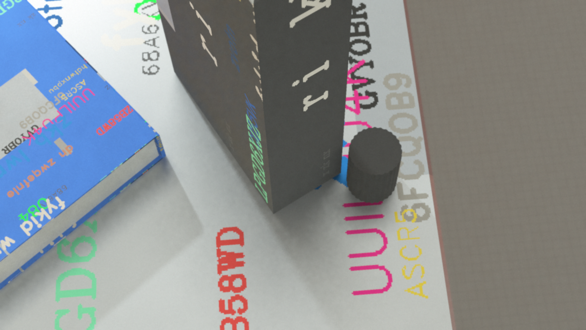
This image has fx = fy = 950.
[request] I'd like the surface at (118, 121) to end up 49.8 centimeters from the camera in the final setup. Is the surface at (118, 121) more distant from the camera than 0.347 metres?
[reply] Yes.
